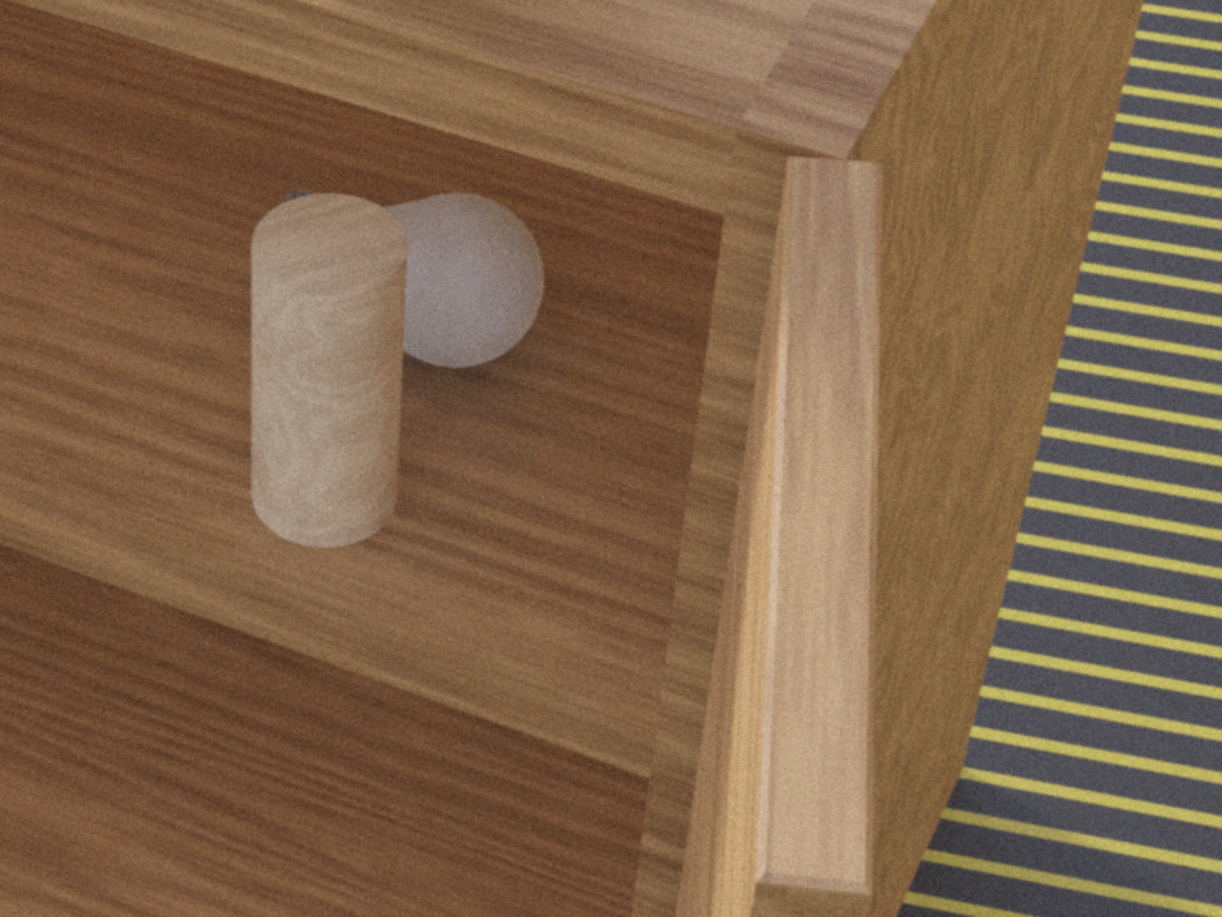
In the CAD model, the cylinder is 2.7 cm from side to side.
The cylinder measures 2.7 cm across.
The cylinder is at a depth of 60.4 cm.
